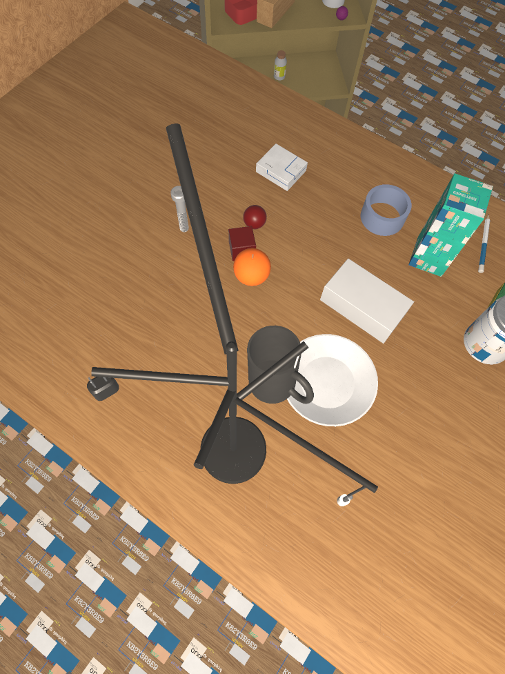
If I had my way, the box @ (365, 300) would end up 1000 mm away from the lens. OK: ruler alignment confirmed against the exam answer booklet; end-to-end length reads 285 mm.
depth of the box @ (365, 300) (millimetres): 920
